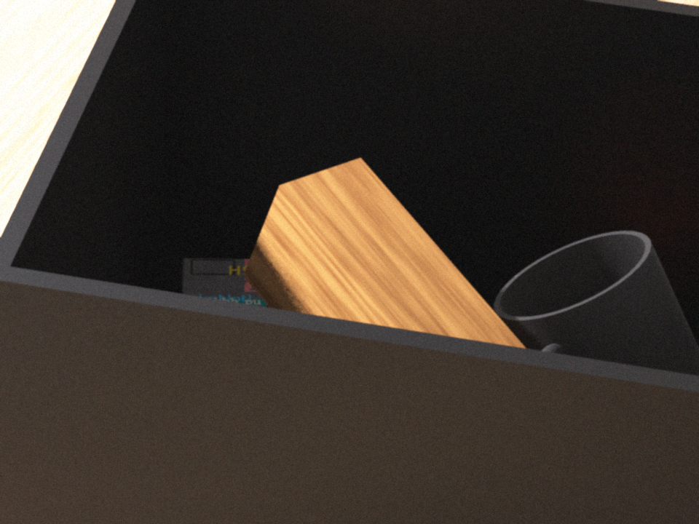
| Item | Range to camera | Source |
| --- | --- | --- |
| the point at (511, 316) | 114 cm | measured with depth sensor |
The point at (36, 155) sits 150.2 cm from the camera.
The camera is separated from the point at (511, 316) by 114 cm.
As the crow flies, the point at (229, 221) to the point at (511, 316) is 30.8 cm.
